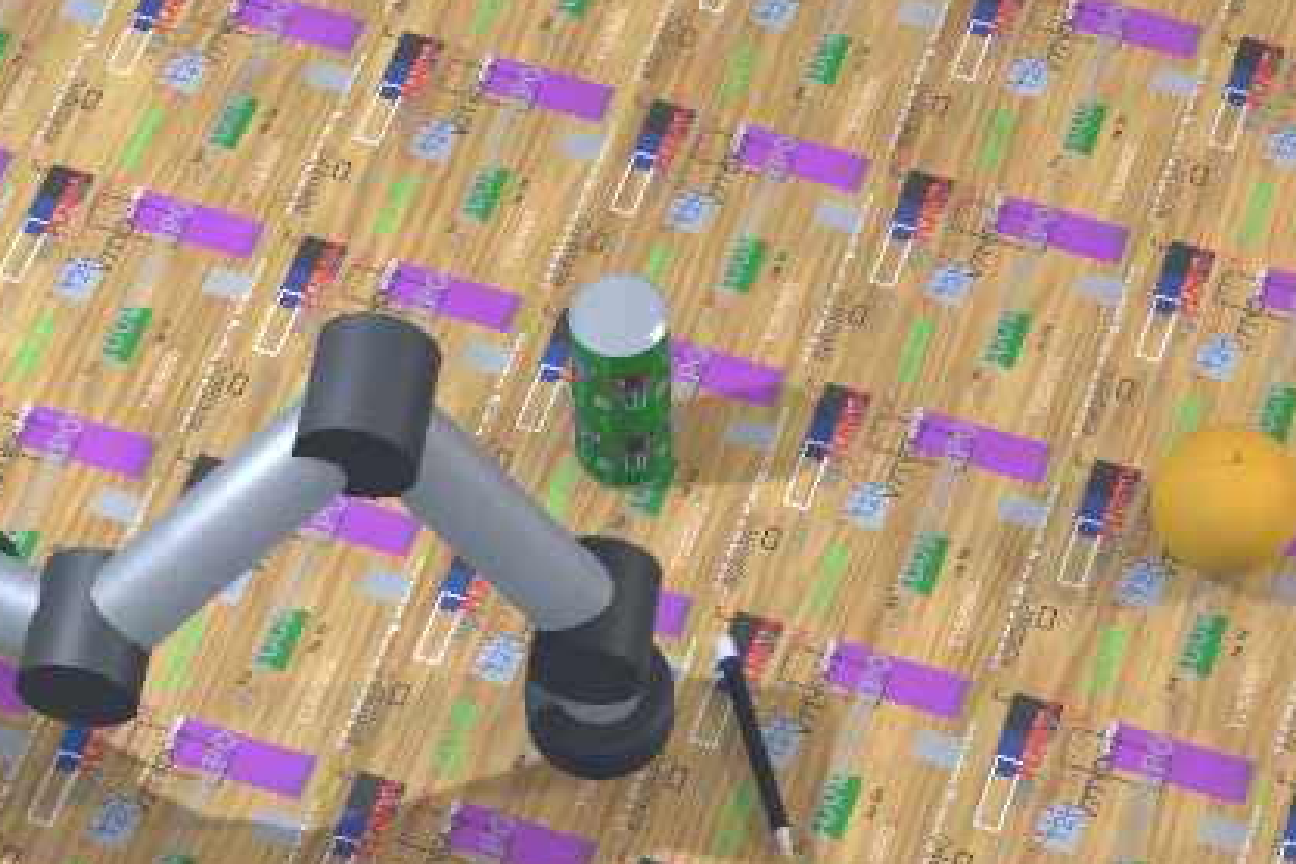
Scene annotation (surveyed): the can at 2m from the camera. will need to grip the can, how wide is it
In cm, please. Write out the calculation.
Depth = 200.0 cm, as given
Edge pixels: (573, 380), (669, 380)
Apparent span = 669 - 573 = 96 px
Focal length ≈ 3730 px
Physical span = depth × apparent span / focal length = 200.0 × 96 / 3730 = 5.1 cm
